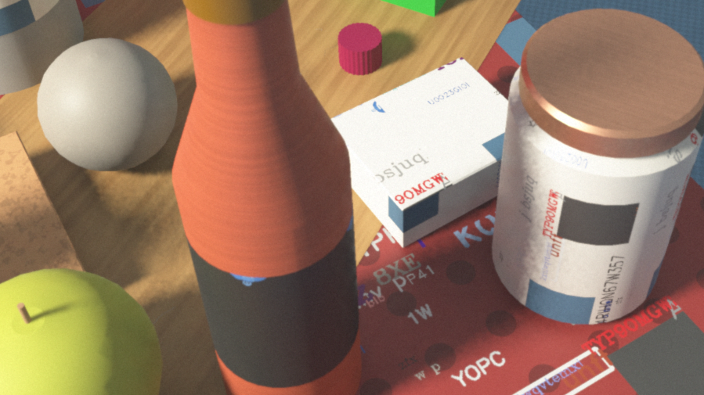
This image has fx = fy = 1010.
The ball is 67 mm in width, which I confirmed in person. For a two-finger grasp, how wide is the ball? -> 67 mm
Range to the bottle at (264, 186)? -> About 329 mm
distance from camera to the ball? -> About 493 mm
